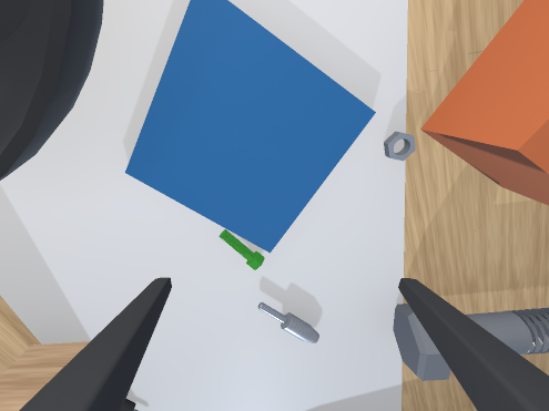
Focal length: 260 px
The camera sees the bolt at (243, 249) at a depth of 0.122 meters.
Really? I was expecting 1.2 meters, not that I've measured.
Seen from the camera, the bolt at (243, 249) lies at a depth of 0.122 meters.
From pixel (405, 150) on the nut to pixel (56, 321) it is 0.208 meters.
